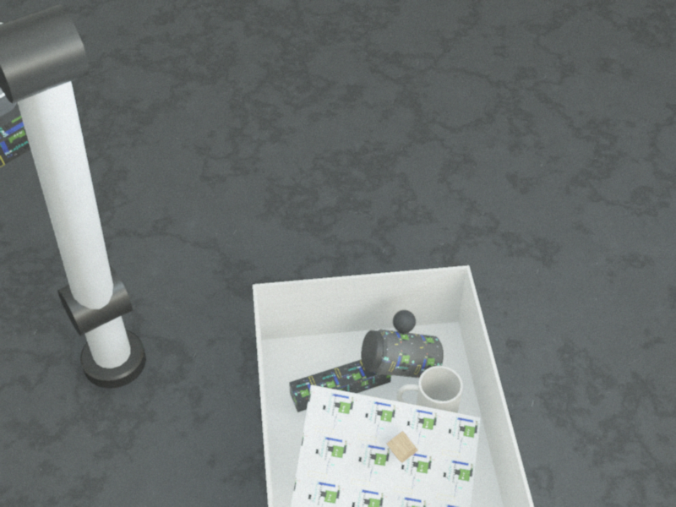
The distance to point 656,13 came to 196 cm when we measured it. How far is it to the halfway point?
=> It works out to 98 cm.
